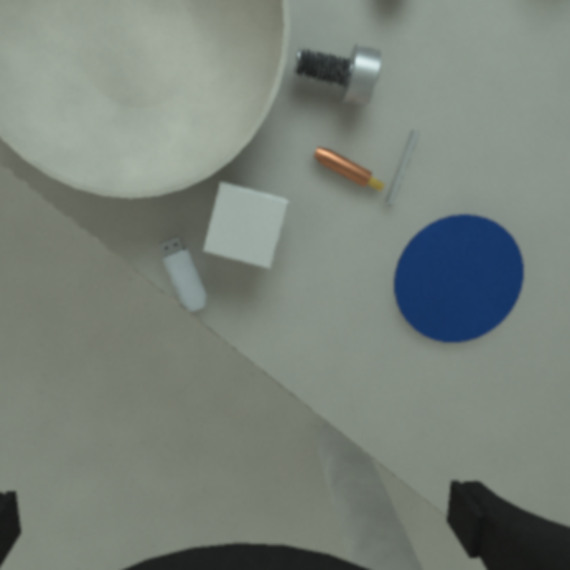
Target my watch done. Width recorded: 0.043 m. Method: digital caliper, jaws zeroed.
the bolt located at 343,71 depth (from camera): 0.315 m
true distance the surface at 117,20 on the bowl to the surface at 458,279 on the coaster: 0.259 m
